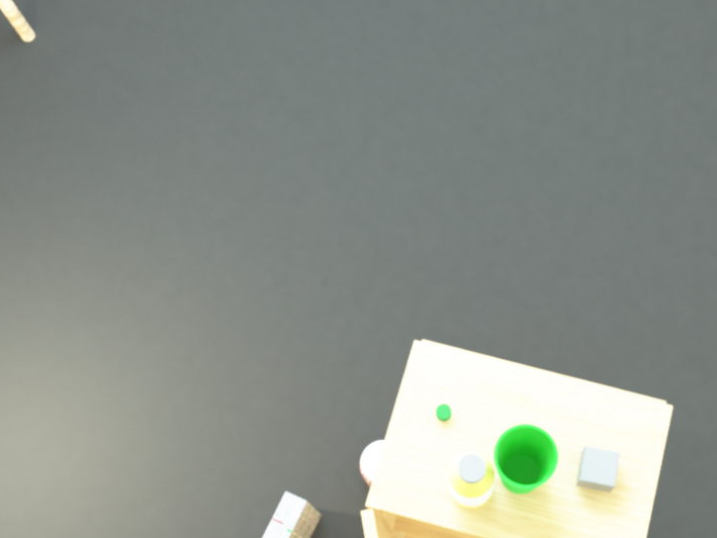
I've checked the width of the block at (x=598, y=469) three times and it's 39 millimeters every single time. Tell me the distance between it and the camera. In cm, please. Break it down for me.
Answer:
Physical size = 3.9 cm (given)
Edges: (578, 466), (616, 472)
Size in pixels = √((616 − 578)² + (472 − 466)²) = 38 px
Focal length ≈ 950 px
Distance from the camera = focal length × physical size / size in pixels = 950 × 3.9 / 38 = 97.5 cm
